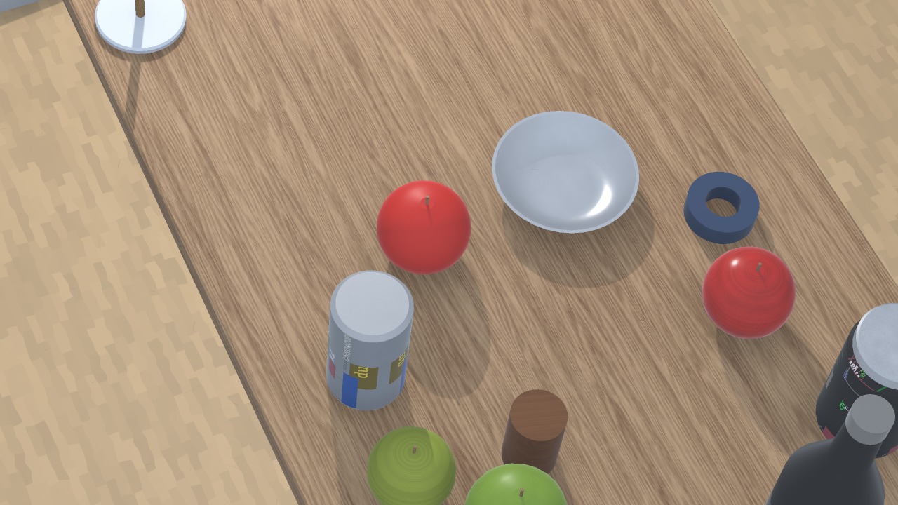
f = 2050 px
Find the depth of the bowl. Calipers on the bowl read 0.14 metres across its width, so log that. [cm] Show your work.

Real size = 14.0 cm (as stated)
Endpoints: (493, 155), (637, 187)
Size in the image = √((637 - 493)² + (187 - 155)²) = 148 px
Depth = focal length × real size / size in the image = 2050 × 14.0 / 148 = 193.9 cm
